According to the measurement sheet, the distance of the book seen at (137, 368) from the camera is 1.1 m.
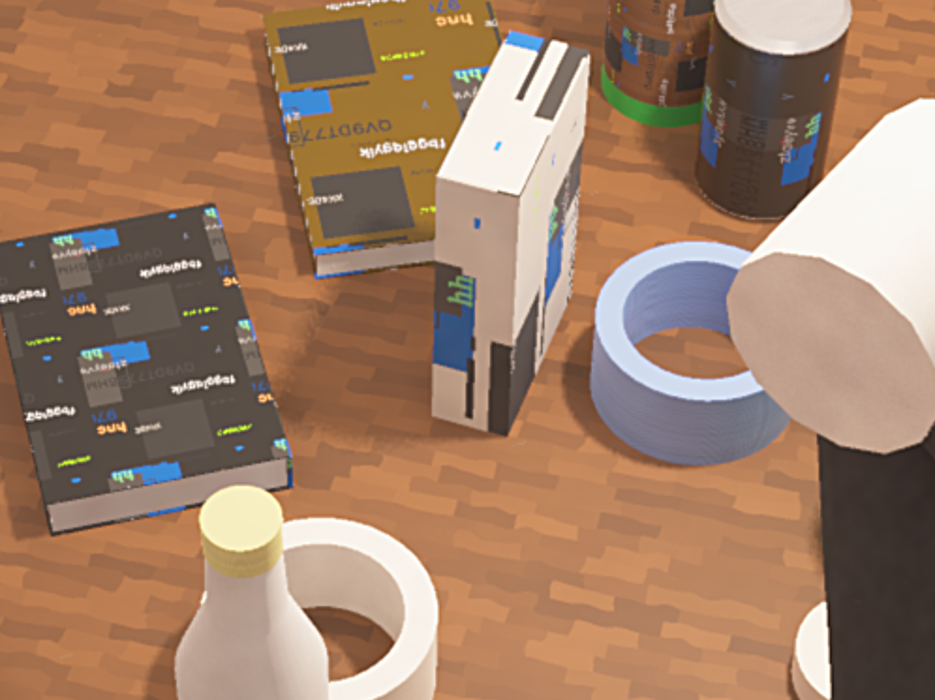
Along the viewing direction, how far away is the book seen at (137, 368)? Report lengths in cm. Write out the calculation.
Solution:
Distance ≈ 110.0 cm (given)
So the depth is 110.0 cm.
